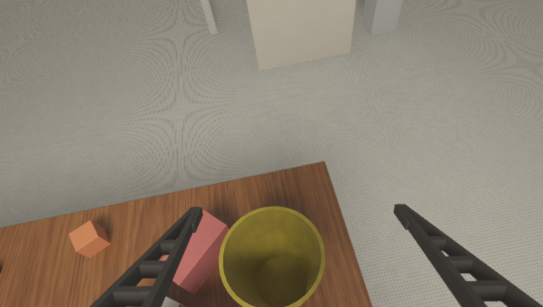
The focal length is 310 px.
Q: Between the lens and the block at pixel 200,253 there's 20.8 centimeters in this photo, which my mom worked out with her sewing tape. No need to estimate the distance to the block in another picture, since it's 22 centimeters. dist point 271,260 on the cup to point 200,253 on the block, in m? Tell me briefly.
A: I get 0.054 m.
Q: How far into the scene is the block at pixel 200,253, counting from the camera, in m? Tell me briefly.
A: The stated value is 0.208 m.
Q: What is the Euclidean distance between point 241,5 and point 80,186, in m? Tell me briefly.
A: It comes to 1.011 m.
